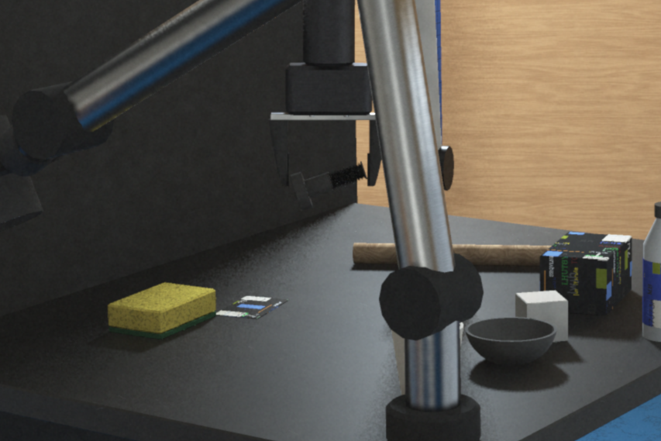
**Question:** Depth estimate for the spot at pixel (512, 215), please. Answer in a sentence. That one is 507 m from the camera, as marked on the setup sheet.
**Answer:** I think there's been a mix-up: it looks like 507 cm, not 507 m.

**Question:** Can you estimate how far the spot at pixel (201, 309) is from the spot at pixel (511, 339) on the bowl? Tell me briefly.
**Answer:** Around 36 cm, point to point.

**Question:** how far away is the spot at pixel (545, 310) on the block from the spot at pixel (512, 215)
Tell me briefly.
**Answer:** roughly 275 cm

